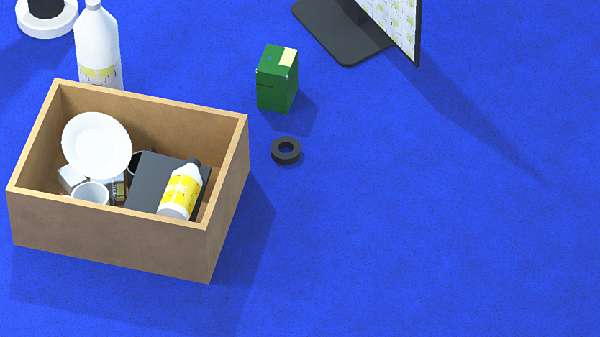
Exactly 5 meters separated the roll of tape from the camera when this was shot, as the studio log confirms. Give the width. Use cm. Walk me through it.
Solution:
Depth: about 500.0 cm (from the question)
Edges: (270, 150), (301, 150)
Span in the image = 301 - 270 = 31 px
Focal length: about 2480 px
Actual span = depth * span in the image / focal length = 500.0 * 31 / 2480 = 6.2 cm
